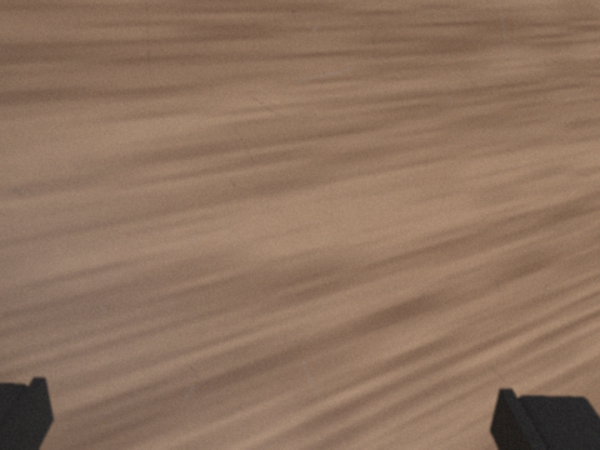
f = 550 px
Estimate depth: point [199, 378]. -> Roughly 12.4 centimeters
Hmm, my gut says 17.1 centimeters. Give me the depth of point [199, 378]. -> Roughly 12.4 centimeters
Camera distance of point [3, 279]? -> Roughly 10.9 centimeters
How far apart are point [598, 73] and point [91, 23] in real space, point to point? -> Roughly 19.7 centimeters
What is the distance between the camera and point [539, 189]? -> Roughly 19.5 centimeters
